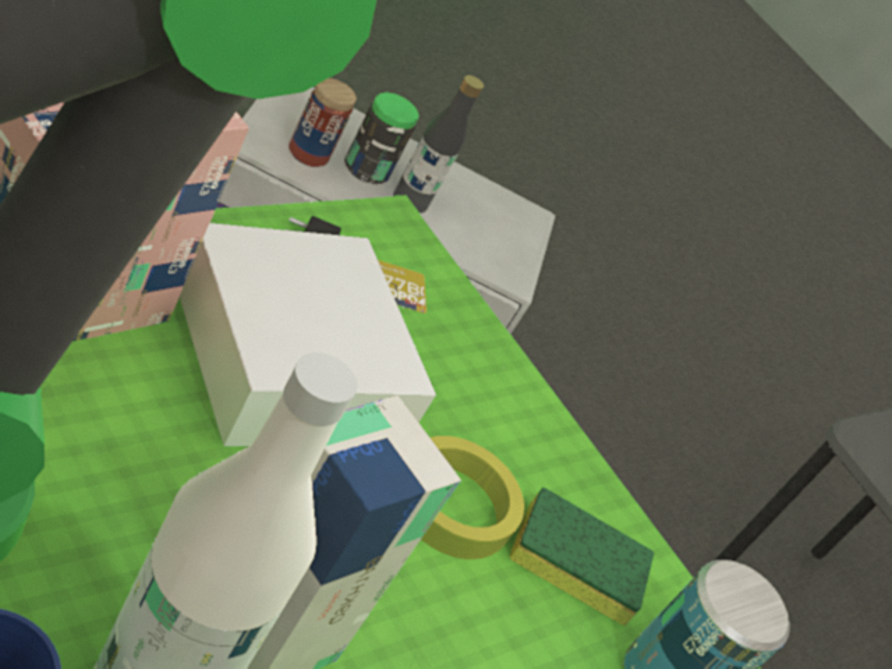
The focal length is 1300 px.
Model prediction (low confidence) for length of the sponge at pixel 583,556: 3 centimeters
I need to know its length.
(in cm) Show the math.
Distance from the camera ≈ 99.0 cm
Edges: (523, 520), (644, 591)
Span in the image = √((644 − 523)² + (591 − 520)²) = 140 px
Physical span = distance from the camera × span in the image / focal length = 99.0 × 140 / 1300 = 10.7 cm
